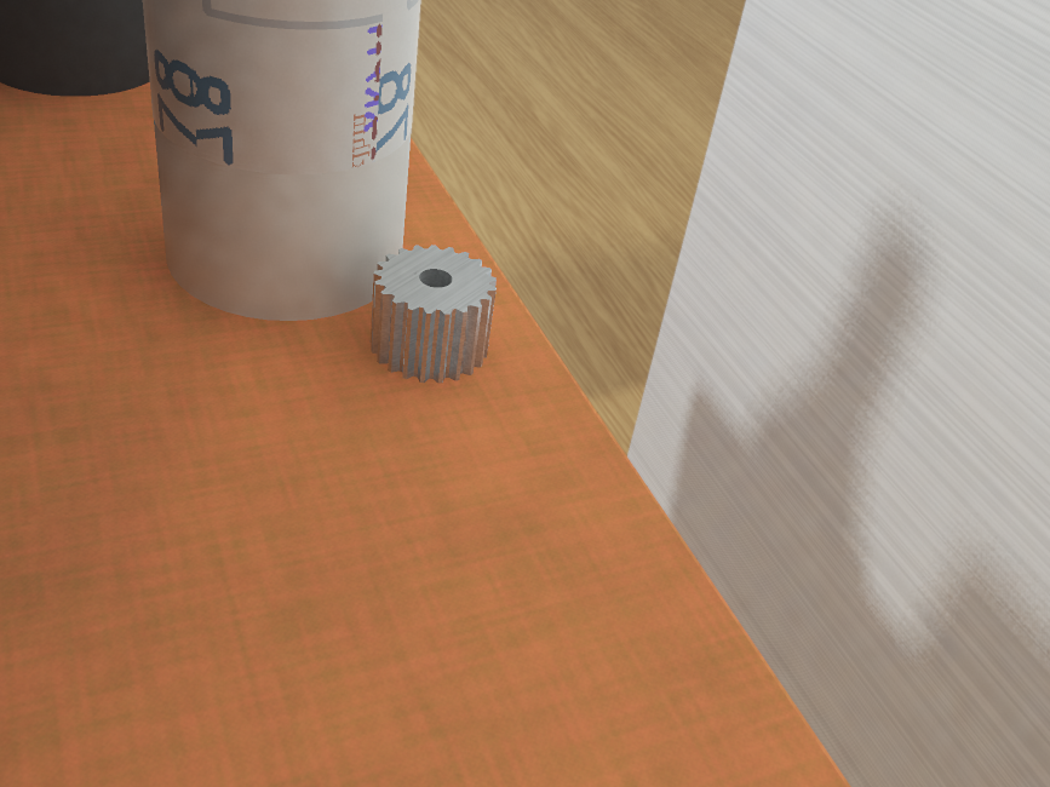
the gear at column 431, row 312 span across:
28 mm
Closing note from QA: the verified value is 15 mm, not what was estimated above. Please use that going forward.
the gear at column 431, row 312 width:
15 mm
